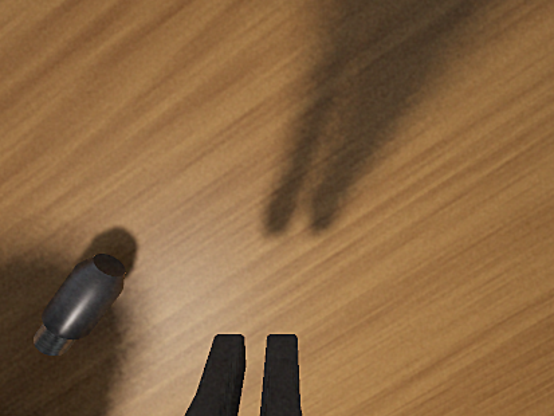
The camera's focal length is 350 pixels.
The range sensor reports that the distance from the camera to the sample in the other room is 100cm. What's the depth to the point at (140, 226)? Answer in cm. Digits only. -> 13.8
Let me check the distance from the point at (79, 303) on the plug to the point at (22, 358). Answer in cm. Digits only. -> 5.6
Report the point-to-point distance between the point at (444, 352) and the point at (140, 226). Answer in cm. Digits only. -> 14.6
